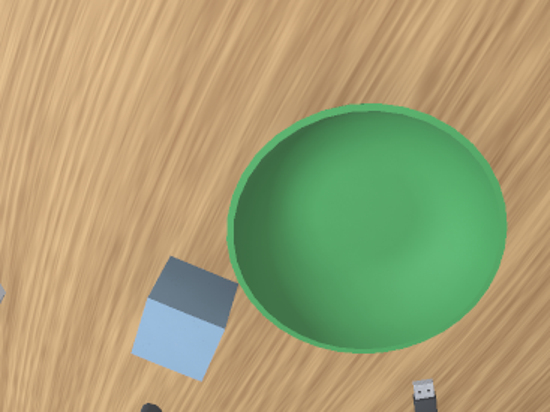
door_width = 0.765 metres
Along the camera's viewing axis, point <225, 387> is 0.303 metres out.
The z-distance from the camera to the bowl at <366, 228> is 0.243 metres.
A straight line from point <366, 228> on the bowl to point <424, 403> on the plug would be 0.124 metres long.
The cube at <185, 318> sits 0.233 metres from the camera.
